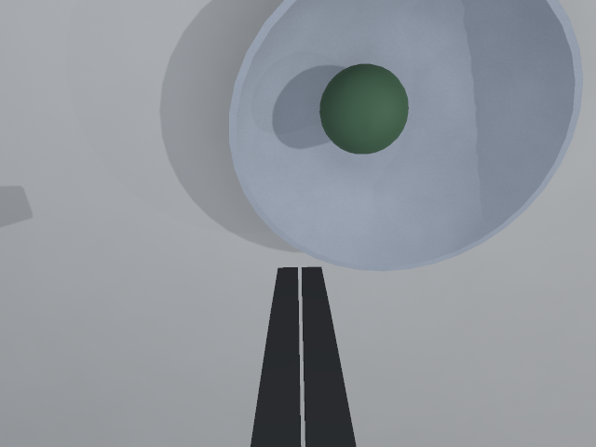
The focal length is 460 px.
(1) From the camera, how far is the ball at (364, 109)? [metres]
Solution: 0.174 m.
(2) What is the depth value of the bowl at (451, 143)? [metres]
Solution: 0.222 m.
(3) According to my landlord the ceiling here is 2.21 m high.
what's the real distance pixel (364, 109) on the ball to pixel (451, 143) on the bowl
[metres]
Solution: 0.069 m.
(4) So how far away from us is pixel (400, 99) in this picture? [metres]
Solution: 0.179 m.
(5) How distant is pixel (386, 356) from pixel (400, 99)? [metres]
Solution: 0.199 m.
